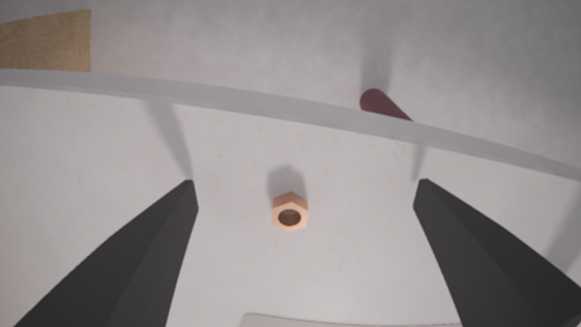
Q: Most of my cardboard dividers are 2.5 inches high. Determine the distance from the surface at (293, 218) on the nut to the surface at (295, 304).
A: approx 3.2 inches
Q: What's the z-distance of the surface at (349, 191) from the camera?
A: Its depth is about 5.3 inches.
